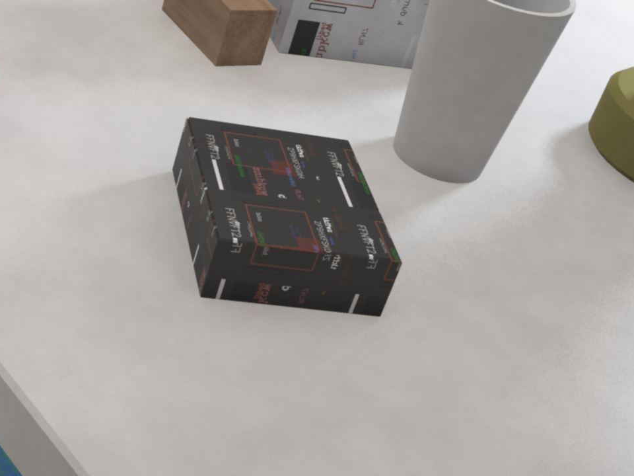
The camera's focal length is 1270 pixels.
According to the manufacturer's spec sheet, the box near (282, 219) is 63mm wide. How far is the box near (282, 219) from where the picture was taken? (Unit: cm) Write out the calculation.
Real size = 6.3 cm (given)
Endpoints: (180, 205), (386, 228)
Size in the image = √((386 - 180)² + (228 - 205)²) = 207 px
Depth = focal length · real size / size in the image = 1270 · 6.3 / 207 = 38.7 cm
